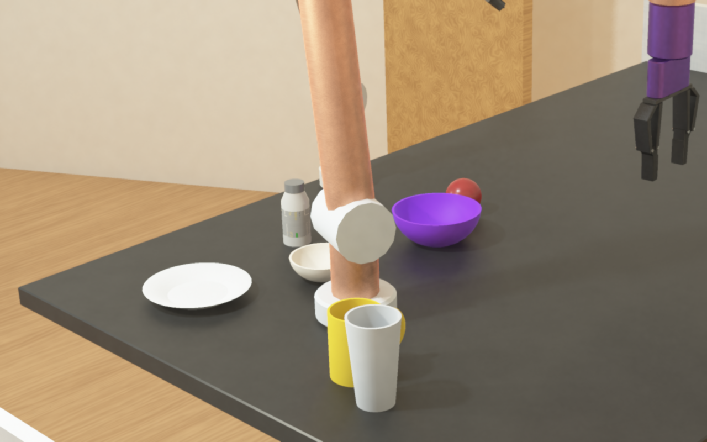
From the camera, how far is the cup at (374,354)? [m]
1.6

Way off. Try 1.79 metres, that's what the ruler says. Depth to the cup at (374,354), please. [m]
1.79

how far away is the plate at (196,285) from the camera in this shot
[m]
2.21

